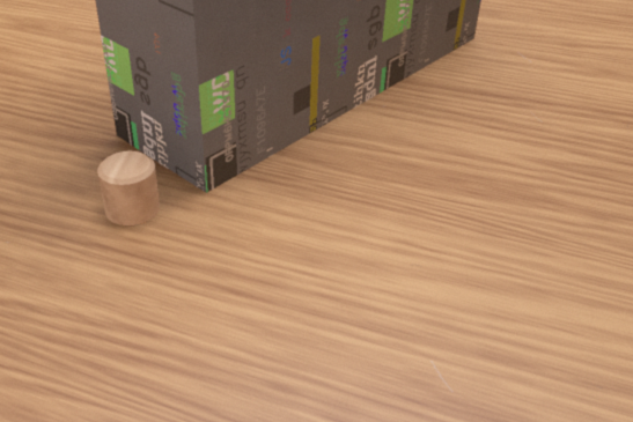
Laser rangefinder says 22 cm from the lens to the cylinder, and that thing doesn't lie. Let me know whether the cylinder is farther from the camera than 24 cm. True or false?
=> False.
